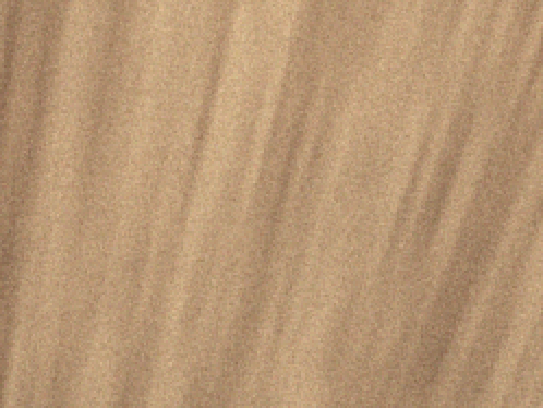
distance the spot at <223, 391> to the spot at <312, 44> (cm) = 6.4
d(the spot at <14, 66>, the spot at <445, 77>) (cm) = 6.4
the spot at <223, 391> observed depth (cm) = 16
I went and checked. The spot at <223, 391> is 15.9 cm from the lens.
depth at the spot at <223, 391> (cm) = 15.9
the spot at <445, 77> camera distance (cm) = 13.2
